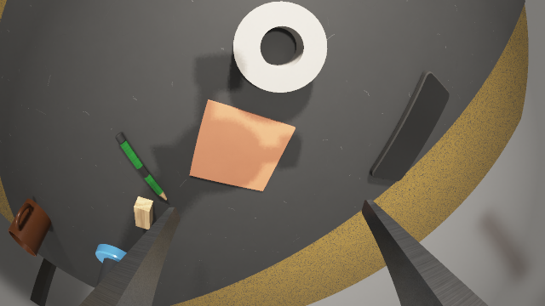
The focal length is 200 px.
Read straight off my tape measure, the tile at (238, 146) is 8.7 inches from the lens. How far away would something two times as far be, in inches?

17.4 inches.

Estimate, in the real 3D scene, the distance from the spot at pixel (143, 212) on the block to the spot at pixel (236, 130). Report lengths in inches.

7.3 inches.

